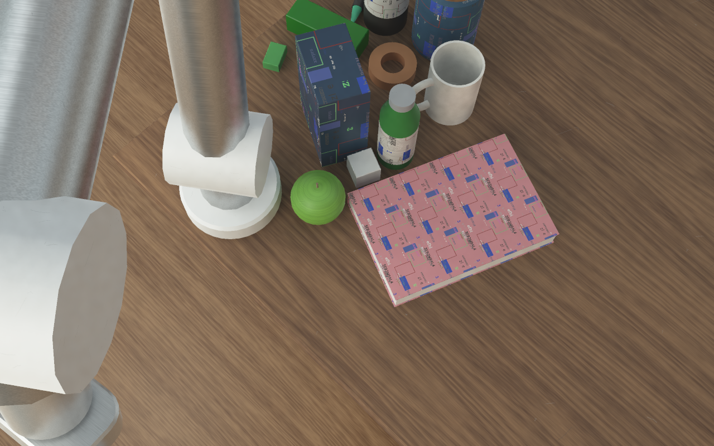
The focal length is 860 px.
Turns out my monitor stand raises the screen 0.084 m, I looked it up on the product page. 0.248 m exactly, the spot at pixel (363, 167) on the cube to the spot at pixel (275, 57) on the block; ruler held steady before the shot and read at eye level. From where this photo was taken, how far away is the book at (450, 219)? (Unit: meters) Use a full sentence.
In camera coordinates, the book at (450, 219) has a depth of 1.256 m.

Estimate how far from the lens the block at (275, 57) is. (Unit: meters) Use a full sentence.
The z-distance from the camera to the block at (275, 57) is 1.372 m.

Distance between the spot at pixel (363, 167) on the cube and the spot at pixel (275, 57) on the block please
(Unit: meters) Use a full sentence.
The straight-line distance between the spot at pixel (363, 167) on the cube and the spot at pixel (275, 57) on the block is 0.248 m.

